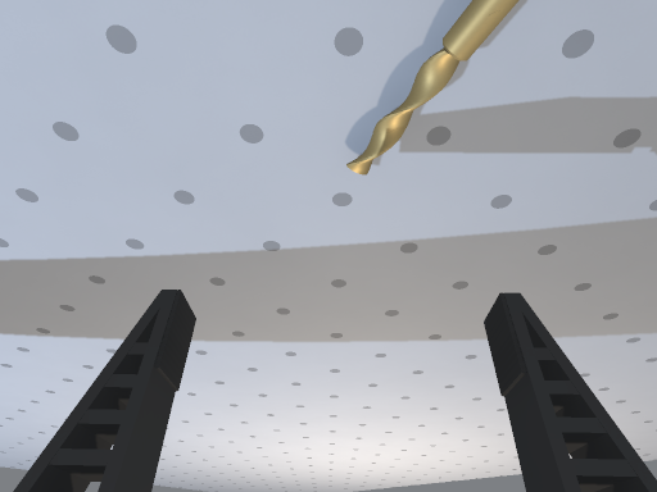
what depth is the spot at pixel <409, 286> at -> 26 cm
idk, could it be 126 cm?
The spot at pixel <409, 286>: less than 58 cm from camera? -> Yep
